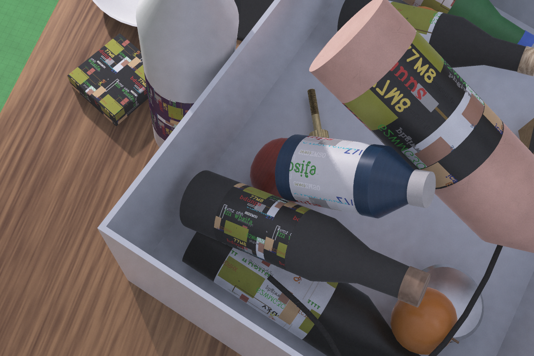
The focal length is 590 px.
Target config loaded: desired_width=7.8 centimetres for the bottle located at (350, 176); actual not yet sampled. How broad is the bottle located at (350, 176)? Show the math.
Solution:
Distance ≈ 49.6 cm
Edge pixels: (349, 212), (361, 142)
Apparent size = √((361 - 349)² + (212 - 142)²) = 71 px
Real size = distance × apparent size / focal length = 49.6 × 71 / 590 = 6.0 cm
